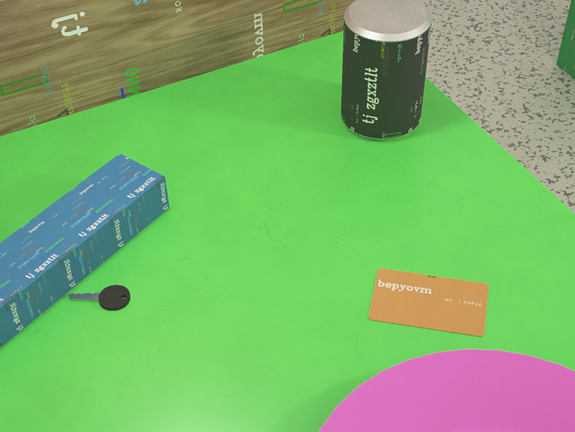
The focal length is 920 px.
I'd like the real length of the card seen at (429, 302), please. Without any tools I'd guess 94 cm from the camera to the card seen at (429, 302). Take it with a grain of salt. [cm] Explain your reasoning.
Distance from the camera ≈ 70.0 cm
Opposite edges: (373, 294), (485, 310)
Apparent size = √((485 - 373)² + (310 - 294)²) = 113 px
Actual size = distance from the camera · apparent size / focal length = 70.0 · 113 / 920 = 8.6 cm
